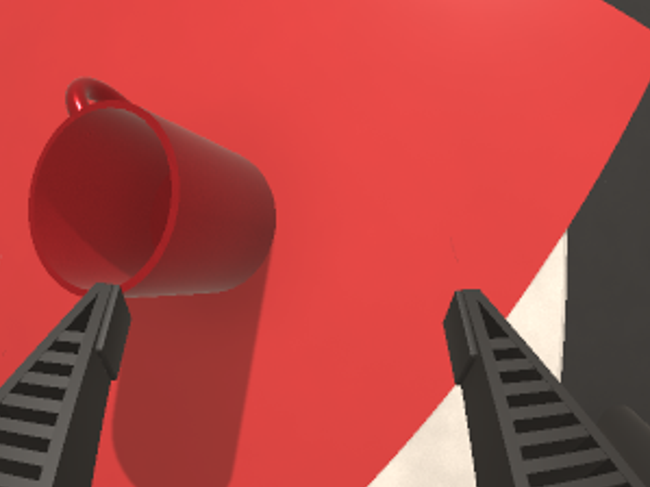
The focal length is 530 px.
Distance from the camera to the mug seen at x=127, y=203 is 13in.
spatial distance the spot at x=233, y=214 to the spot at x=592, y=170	8in.
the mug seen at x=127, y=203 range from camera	13in.
